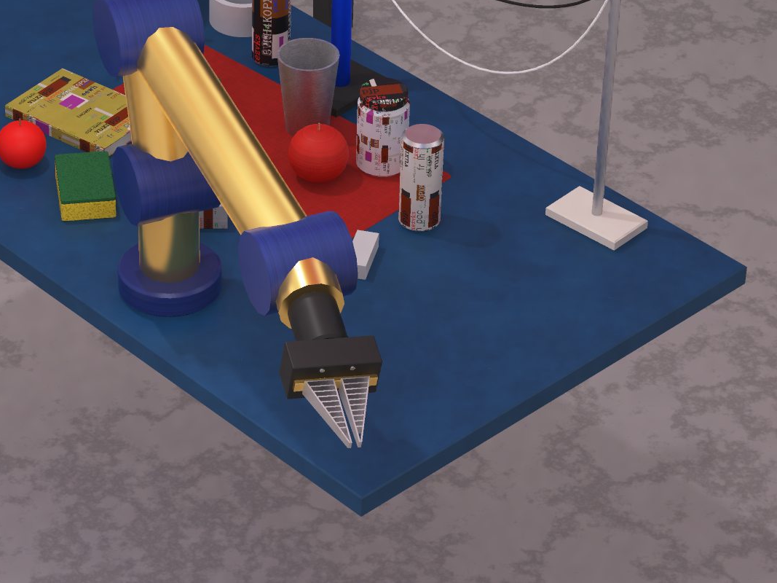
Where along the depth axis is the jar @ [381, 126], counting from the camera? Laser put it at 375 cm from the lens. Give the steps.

Depth = 375.0 cm, as given
So the depth is 375.0 cm.
